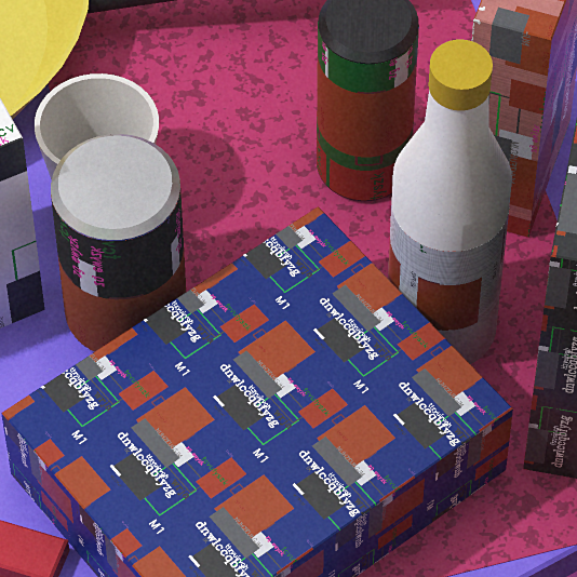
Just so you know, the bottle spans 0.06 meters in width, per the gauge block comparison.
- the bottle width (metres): 0.06
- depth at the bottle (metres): 1.51
